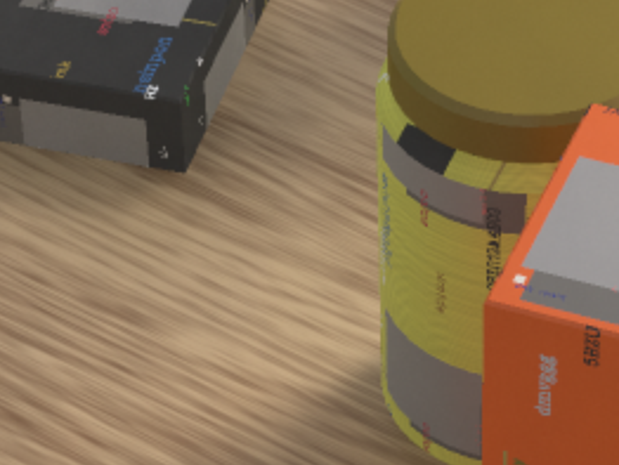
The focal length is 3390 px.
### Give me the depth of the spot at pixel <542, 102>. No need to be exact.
I'd say 31 inches.

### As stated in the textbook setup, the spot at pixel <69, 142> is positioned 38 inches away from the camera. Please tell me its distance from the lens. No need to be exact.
The camera is 38 inches from the spot at pixel <69, 142>.

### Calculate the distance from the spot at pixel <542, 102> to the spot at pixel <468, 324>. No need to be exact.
Straight line: 3 inches.

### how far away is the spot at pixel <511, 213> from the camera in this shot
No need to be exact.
31 inches from the camera.

